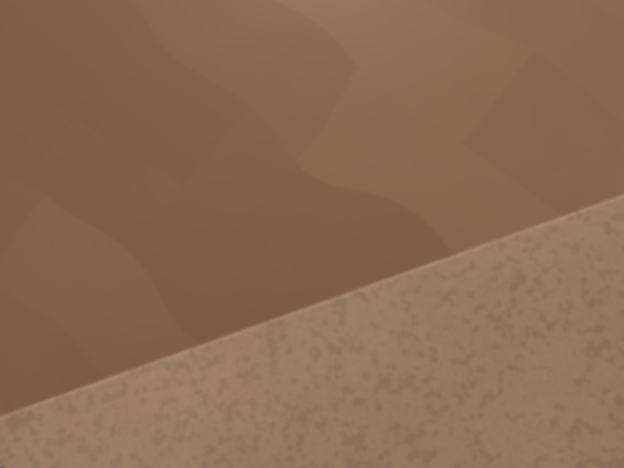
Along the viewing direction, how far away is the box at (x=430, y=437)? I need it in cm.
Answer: 15.3 centimeters
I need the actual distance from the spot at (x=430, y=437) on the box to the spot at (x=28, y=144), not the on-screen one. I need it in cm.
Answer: 13 centimeters
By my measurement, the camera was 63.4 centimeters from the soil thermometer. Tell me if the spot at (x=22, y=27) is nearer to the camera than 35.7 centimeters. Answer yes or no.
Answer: Yes
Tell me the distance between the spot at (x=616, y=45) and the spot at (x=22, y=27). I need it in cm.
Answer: 14.9 centimeters
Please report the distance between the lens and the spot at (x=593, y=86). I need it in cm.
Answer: 20.2 centimeters
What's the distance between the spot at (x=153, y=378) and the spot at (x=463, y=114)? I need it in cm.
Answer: 9.3 centimeters
